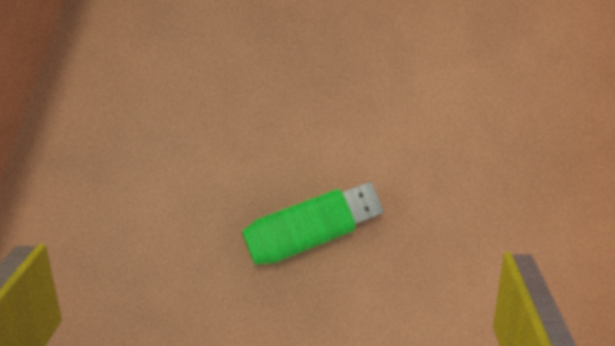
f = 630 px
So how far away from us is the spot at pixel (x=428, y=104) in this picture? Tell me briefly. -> About 24.2 centimetres from the camera.
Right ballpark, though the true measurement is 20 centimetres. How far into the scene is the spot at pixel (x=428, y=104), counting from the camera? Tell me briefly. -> Depth: 20 centimetres.
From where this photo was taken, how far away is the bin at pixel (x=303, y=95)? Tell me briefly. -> 19.4 centimetres from the camera.
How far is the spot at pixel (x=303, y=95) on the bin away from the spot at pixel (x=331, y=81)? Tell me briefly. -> It comes to 1 centimetre.
